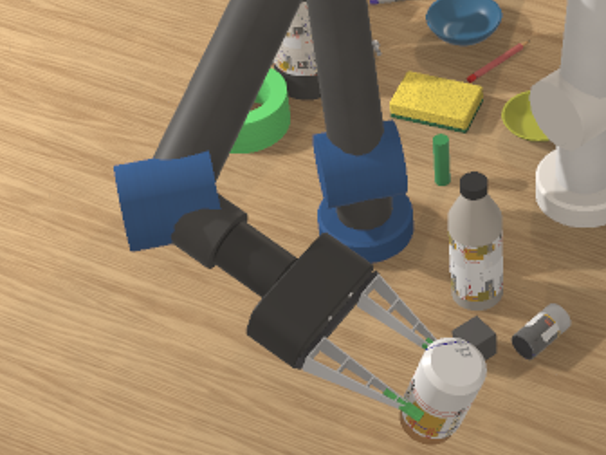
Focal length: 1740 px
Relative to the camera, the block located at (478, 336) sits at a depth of 1.86 m.
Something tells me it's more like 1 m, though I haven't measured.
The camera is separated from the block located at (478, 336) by 1.86 m.
